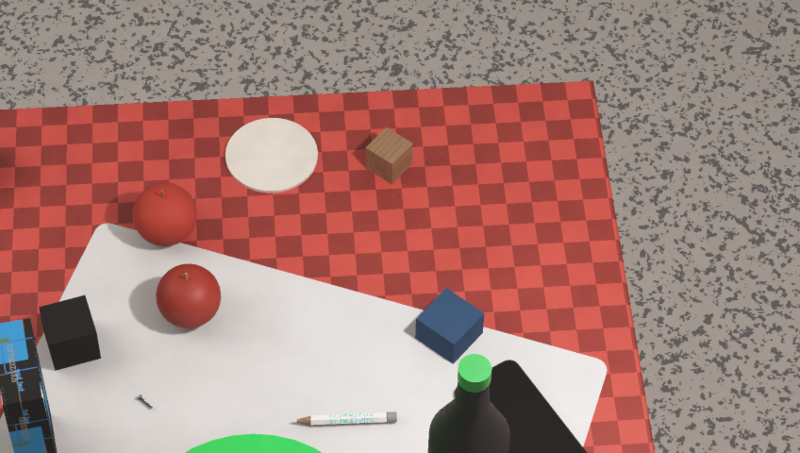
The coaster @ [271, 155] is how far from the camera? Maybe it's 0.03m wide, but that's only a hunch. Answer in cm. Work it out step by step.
Physical size ≈ 10.3 cm
Opposite edges: (225, 155), (317, 155)
Size in the image = 317 − 225 = 92 px
Focal length ≈ 2200 px
Distance from the camera = focal length × physical size ÷ size in the image = 2200 × 10.3 ÷ 92 = 246.3 cm
